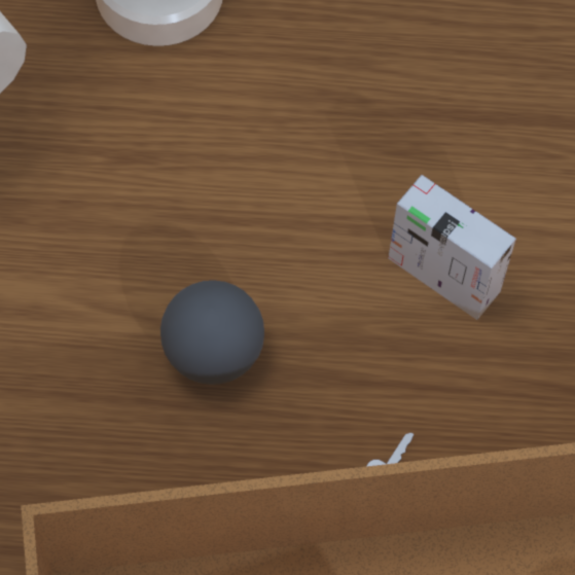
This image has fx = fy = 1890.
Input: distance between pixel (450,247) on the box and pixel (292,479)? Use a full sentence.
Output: The 3D distance between pixel (450,247) on the box and pixel (292,479) comes to 20.6 cm.
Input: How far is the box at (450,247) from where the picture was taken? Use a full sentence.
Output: Relative to the camera, the box at (450,247) sits at a depth of 119.6 cm.
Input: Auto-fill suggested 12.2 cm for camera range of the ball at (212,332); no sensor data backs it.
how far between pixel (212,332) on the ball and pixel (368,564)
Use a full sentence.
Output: The Euclidean distance from pixel (212,332) on the ball to pixel (368,564) measures 17.4 cm.
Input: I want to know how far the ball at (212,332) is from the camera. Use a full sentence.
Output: Along the camera's viewing axis, the ball at (212,332) is 117.5 cm out.
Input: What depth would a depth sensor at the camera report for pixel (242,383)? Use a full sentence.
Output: Along the camera's viewing axis, pixel (242,383) is 123 cm out.
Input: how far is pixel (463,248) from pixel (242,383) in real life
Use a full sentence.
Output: The segment joining pixel (242,383) and pixel (463,248) has a length of 17 cm.
